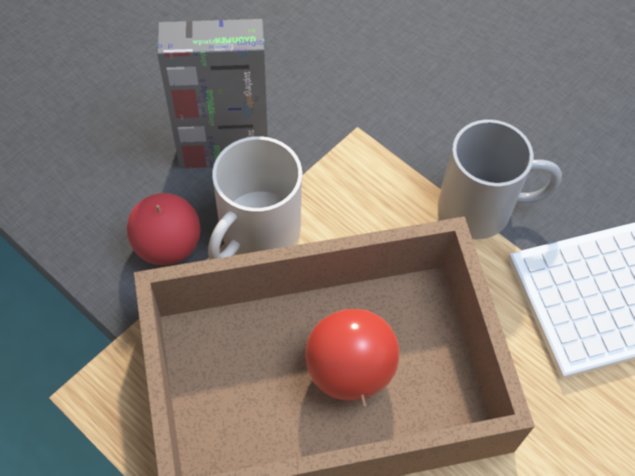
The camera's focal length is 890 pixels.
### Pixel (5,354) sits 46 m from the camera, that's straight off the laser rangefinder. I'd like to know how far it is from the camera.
About 1.804 m, going by the photo. Is 46 m a typo?

